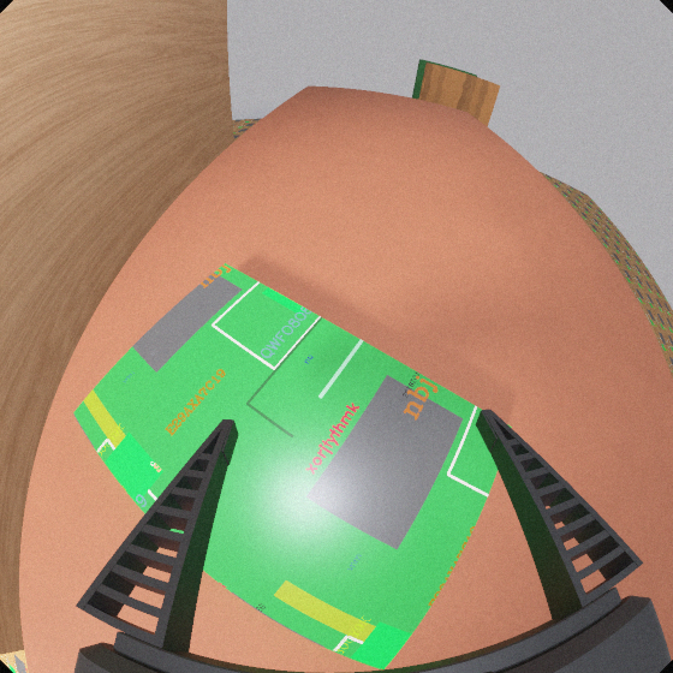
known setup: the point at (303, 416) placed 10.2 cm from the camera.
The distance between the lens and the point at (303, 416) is 10.2 cm.
